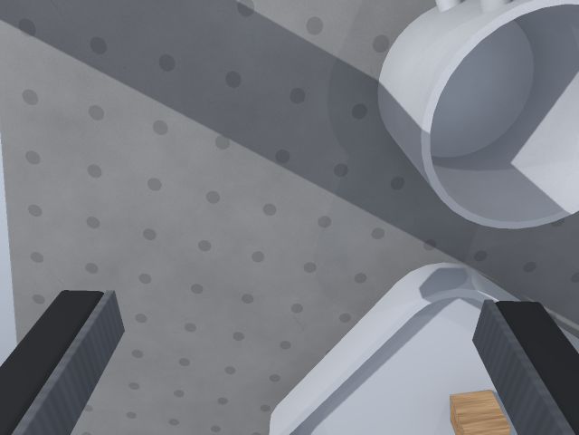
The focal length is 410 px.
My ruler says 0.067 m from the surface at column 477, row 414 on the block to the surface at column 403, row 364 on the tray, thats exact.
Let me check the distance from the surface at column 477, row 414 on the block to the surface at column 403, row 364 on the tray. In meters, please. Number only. 0.067
